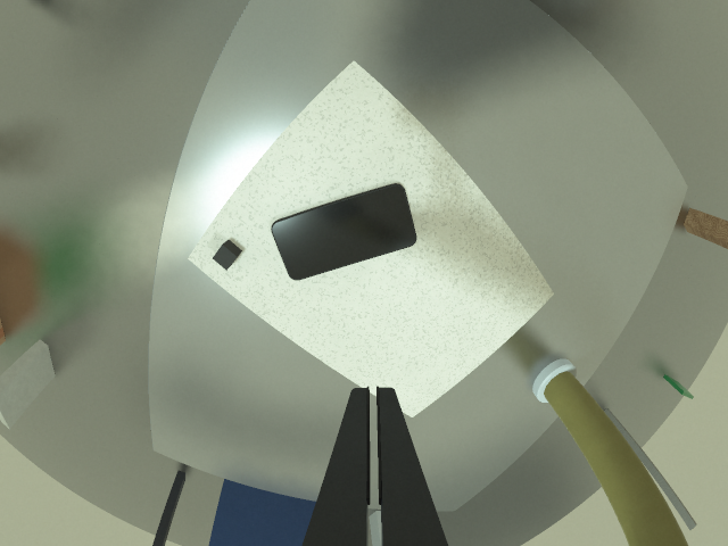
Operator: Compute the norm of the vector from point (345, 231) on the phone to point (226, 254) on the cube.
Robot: 13.3 centimeters
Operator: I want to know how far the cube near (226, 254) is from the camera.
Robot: 30.8 centimeters
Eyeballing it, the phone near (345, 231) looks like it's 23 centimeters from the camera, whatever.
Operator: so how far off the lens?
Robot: 32.4 centimeters
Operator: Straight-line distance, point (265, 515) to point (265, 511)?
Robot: 3 centimeters
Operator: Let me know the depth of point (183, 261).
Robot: 32.8 centimeters
